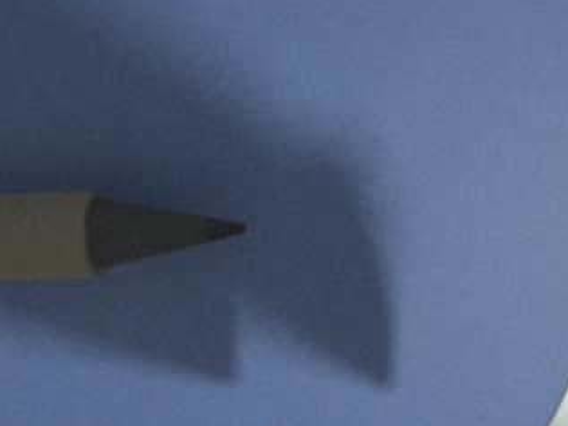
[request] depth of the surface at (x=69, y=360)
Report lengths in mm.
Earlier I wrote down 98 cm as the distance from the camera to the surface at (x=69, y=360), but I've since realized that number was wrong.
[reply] About 206 millimeters
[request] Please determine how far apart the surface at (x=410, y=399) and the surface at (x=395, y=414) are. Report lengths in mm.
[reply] About 5 millimeters
